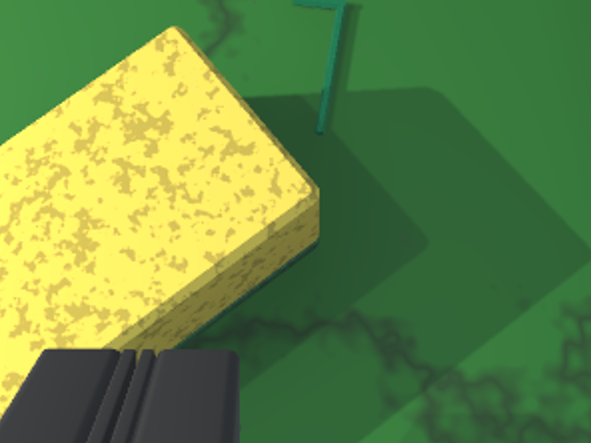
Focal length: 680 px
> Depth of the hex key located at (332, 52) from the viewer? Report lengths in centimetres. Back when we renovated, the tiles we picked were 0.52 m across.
22 centimetres
